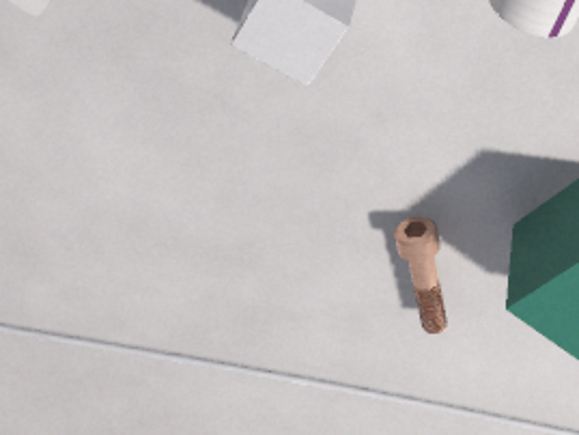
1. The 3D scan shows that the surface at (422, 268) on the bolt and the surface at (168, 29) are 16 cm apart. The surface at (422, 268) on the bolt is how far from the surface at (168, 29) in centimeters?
16
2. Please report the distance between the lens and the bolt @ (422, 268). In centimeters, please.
52.2
